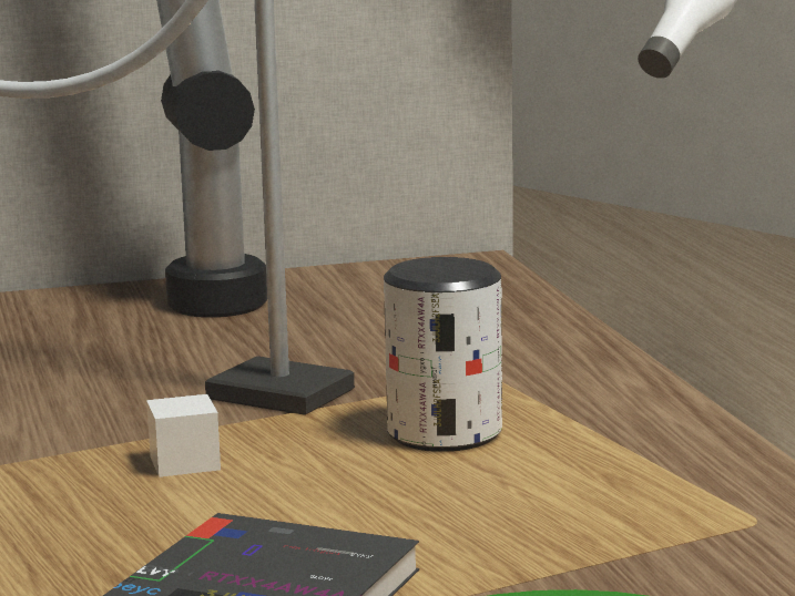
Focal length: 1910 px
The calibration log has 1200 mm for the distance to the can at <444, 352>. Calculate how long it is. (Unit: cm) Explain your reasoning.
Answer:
Distance from the camera = 120.0 cm (from the question)
Opposite edges: (441, 257), (445, 451)
Apparent span = √((445 − 441)² + (451 − 257)²) = 194 px
Actual span = distance from the camera × apparent span / focal length = 120.0 × 194 / 1910 = 12.2 cm
